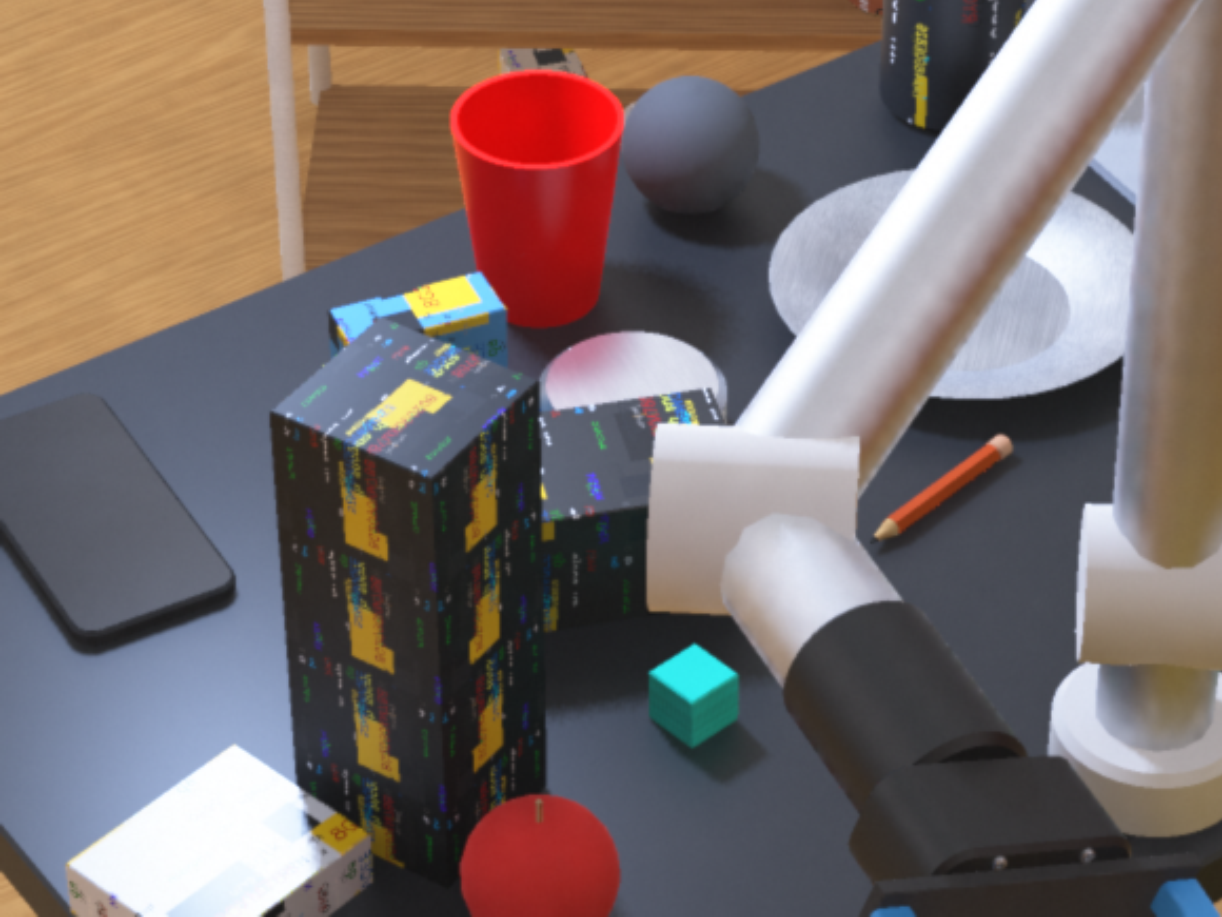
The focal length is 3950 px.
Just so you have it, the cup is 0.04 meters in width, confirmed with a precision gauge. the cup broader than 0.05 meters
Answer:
No.
